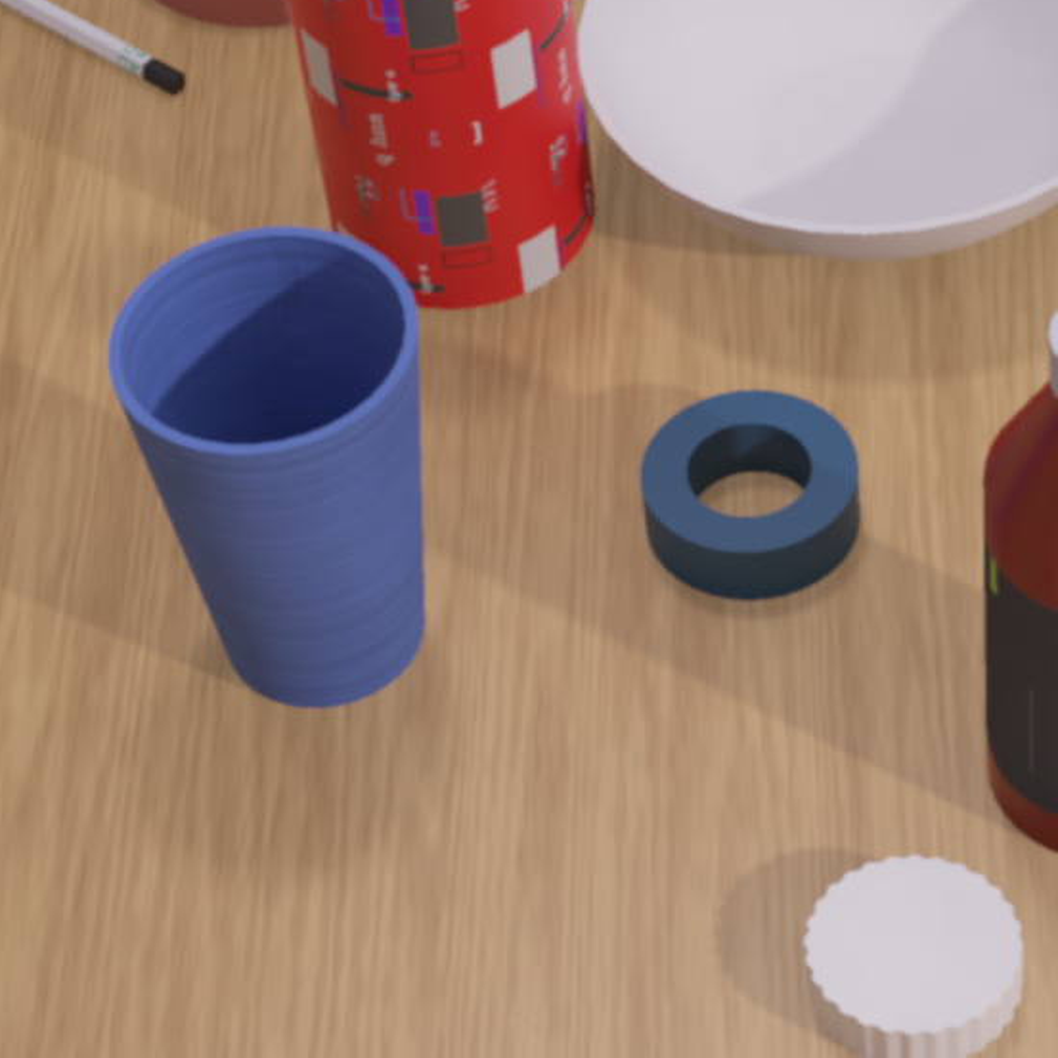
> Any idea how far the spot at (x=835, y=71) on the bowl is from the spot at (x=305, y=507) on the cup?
27.5 cm
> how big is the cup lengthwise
12.3 cm
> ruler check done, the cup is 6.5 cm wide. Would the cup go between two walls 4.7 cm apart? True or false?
False
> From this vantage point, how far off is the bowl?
107.8 cm
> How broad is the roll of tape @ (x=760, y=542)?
5.4 cm
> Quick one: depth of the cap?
86.4 cm
